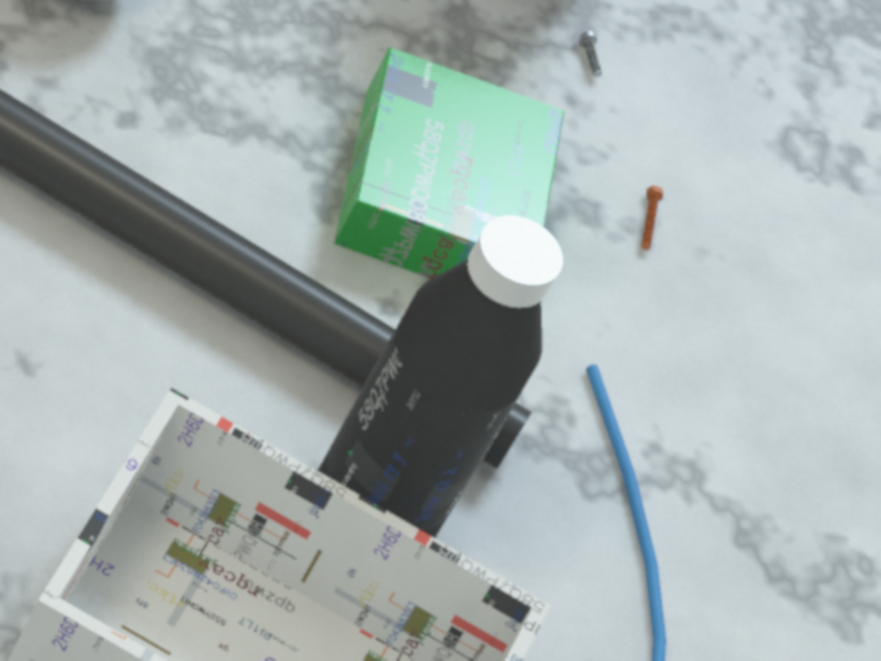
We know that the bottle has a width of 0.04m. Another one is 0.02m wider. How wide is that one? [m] It works out to 0.06m.
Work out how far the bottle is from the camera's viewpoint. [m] It's 1.53m away.
